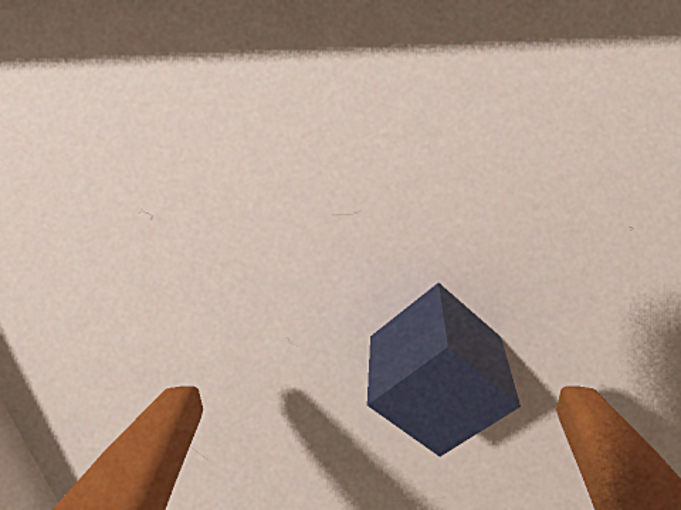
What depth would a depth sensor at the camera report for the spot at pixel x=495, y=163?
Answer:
approx. 103 mm
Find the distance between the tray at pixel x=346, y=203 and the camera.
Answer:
approx. 111 mm
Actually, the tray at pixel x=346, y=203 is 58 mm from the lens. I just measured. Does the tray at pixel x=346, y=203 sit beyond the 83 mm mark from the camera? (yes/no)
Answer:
no
